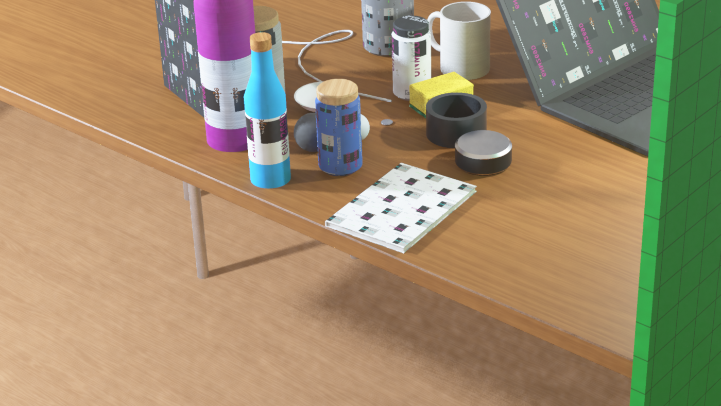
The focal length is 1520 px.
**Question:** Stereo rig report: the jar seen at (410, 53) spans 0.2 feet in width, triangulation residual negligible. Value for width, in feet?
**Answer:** 0.2 feet wide.

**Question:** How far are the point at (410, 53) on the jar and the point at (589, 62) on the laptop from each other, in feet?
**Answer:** It comes to 1 foot.

